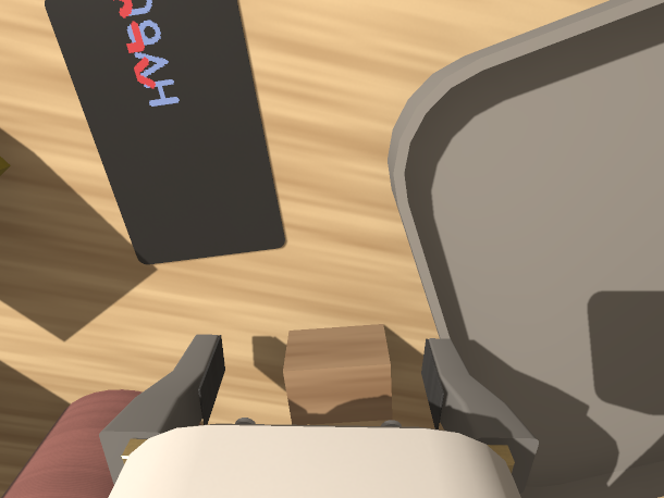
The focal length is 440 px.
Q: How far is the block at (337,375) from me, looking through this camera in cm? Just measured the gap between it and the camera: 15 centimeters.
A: 15 centimeters.
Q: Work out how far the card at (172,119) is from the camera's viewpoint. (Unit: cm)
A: 14 centimeters.
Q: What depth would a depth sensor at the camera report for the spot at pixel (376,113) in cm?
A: 14 centimeters.
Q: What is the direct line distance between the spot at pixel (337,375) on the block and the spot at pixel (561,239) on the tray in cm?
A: 9 centimeters.
